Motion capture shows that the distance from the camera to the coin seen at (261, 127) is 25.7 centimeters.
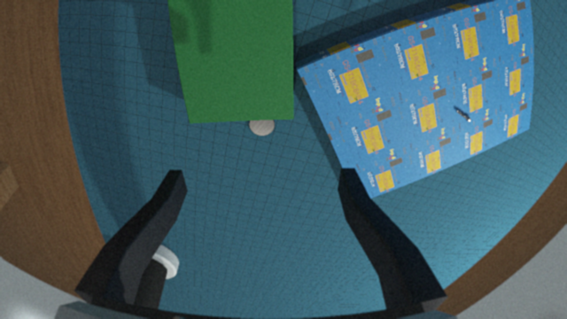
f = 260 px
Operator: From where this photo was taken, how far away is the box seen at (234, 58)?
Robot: The depth is 18.3 centimeters.
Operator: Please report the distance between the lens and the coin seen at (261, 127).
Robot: Depth: 25.7 centimeters.
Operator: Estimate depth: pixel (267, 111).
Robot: 21.1 centimeters.
